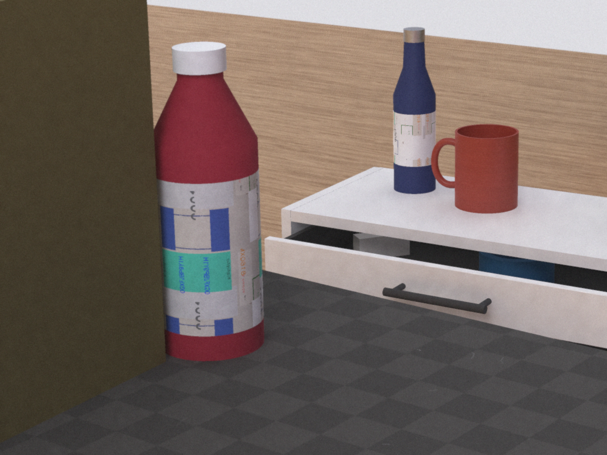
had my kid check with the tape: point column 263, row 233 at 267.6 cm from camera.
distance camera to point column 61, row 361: 61.6 cm
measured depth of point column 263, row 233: 267.6 cm
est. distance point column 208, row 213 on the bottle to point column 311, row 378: 8 cm
